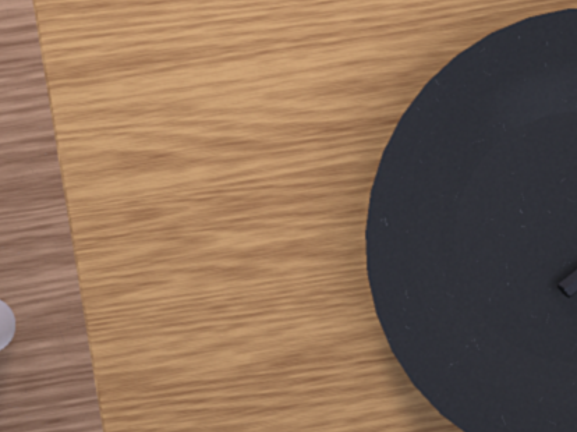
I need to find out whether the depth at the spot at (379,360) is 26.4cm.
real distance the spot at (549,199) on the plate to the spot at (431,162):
6.6cm.
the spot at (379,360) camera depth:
30.6cm.
